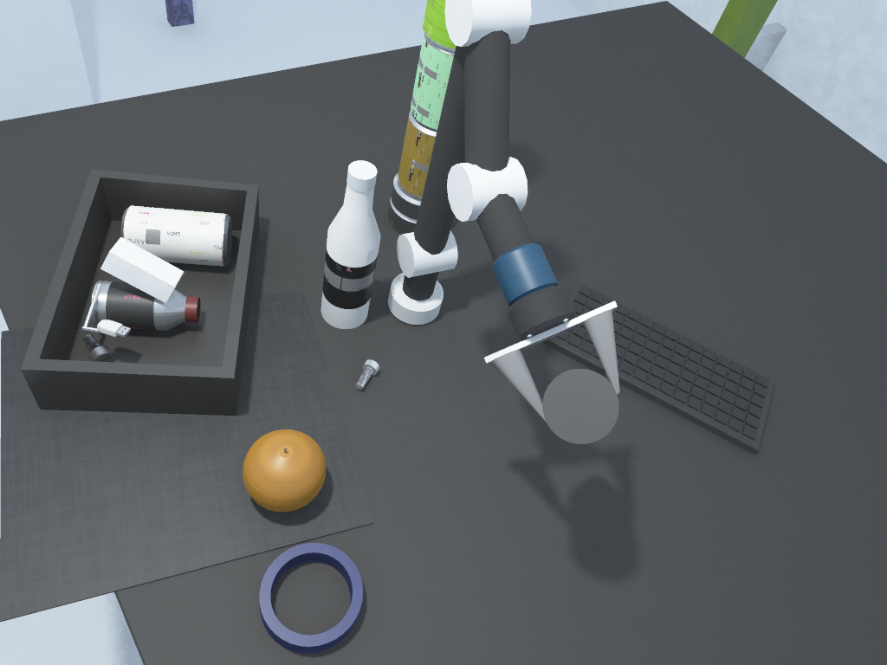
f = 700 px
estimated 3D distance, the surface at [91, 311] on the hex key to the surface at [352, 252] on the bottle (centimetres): 28.8
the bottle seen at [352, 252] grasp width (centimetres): 5.8
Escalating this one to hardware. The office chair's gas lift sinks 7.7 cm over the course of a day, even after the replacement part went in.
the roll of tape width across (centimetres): 9.4
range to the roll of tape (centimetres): 67.3
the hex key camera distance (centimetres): 75.2
